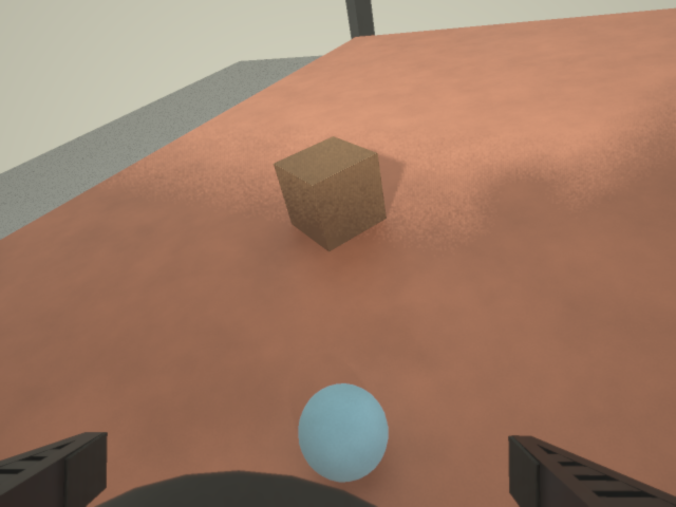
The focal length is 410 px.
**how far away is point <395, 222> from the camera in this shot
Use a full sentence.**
Point <395, 222> sits 33.6 cm from the camera.

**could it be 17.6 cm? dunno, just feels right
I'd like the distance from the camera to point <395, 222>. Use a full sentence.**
Measured from the camera, point <395, 222> is 33.6 cm away.

